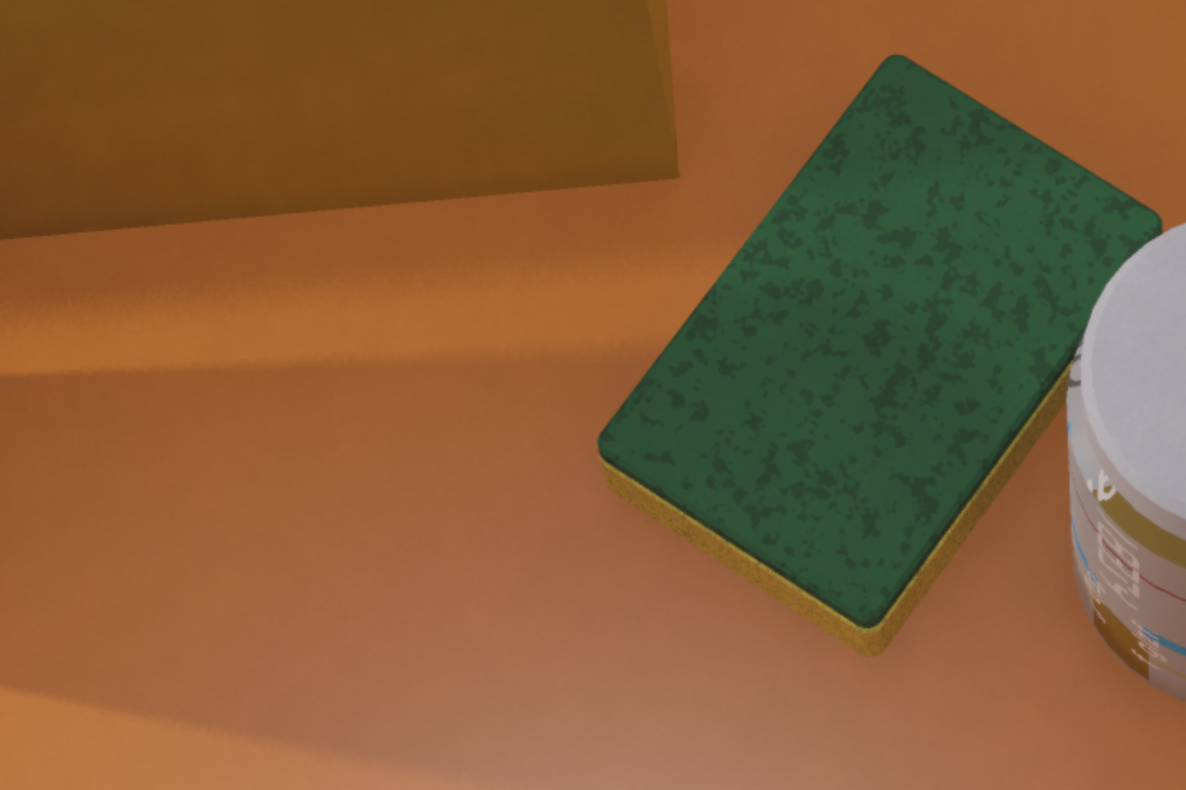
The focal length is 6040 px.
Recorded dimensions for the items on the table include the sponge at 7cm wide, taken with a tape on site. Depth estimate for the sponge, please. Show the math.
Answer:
Physical span = 7.0 cm, as given
Edge pixels: (741, 247), (1026, 455)
Apparent span = sqrt((1026 - 741)^2 + (455 - 247)^2) = 353 px
Distance from the camera = focal length * physical span / apparent span = 6040 * 7.0 / 353 = 119.8 cm
